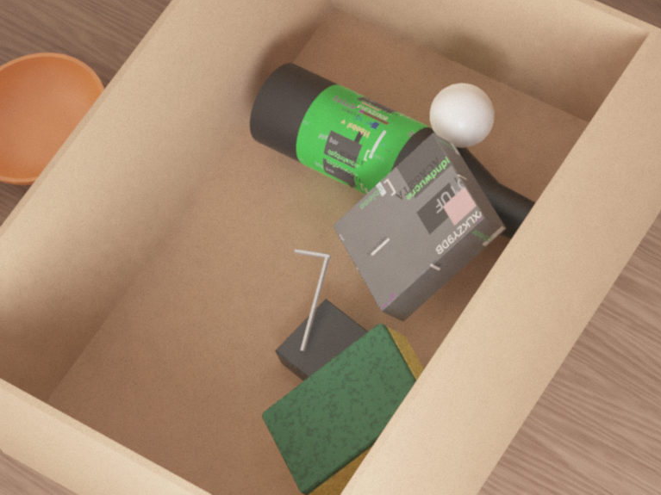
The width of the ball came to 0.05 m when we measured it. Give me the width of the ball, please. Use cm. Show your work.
Physical size ≈ 5.0 cm, as given
No estimate is needed, so the answer is 5.0 cm.
